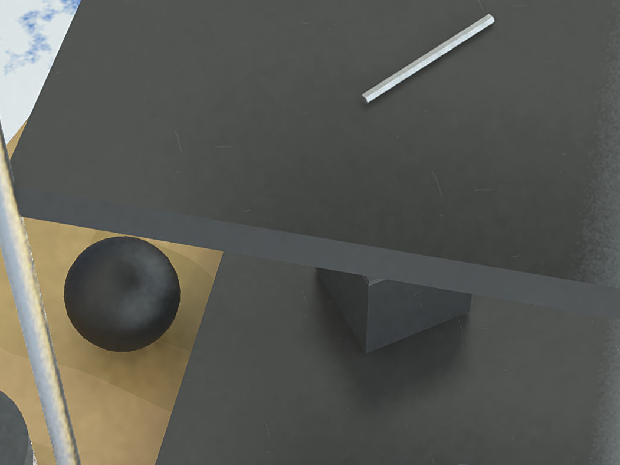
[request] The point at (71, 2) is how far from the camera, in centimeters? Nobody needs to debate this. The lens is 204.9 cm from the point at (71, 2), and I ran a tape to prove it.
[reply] 204.9 cm
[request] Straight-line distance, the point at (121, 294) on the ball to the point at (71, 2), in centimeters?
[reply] 133.5 cm
